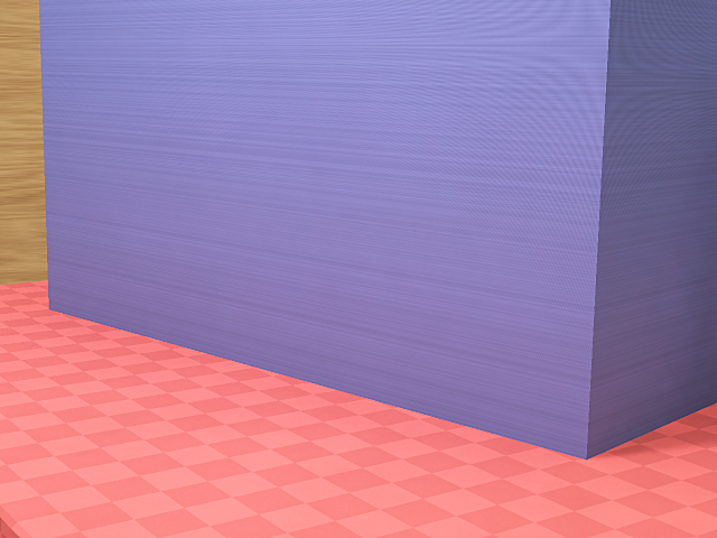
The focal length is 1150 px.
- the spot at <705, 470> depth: 18.1in.
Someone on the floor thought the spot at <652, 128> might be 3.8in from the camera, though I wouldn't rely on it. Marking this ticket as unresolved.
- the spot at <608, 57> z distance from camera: 17.4in.
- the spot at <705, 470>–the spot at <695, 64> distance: 6.8in.
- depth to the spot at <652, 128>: 18.7in.
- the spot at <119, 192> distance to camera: 26.4in.
